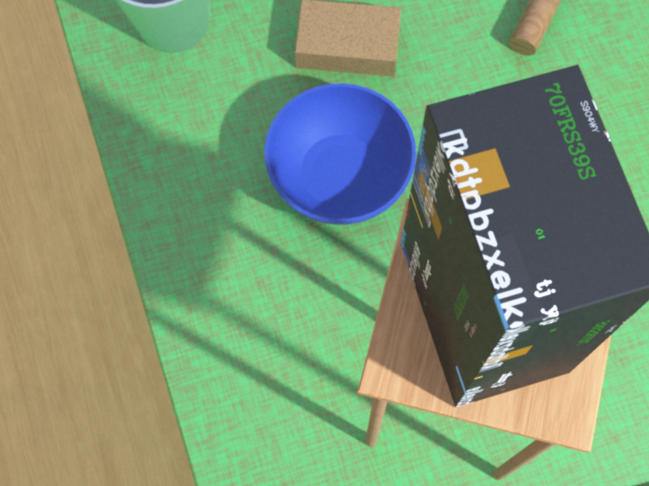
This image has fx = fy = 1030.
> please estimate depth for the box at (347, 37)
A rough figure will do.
Approximately 86 cm.
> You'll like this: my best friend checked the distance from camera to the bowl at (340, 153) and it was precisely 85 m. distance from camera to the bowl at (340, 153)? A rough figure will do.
I think there's been a mix-up: it looks like 85 cm, not 85 m.
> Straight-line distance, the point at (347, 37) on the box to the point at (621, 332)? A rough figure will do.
Approximately 33 cm.
